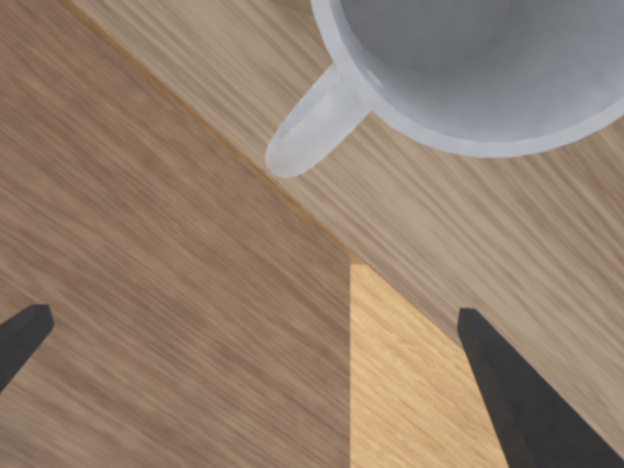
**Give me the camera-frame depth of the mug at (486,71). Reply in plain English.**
It's about 146 millimetres away.

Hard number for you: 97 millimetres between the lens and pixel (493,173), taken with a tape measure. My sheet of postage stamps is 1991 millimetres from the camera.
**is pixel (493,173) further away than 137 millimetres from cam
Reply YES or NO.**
NO.

